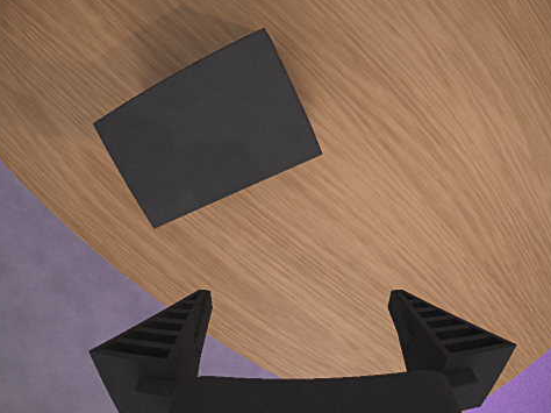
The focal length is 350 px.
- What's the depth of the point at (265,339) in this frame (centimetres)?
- 34.6 centimetres.
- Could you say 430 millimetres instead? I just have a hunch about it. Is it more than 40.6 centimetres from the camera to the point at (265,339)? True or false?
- False.
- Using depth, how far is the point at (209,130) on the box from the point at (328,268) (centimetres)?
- 18.2 centimetres.
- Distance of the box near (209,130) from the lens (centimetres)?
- 17.4 centimetres.
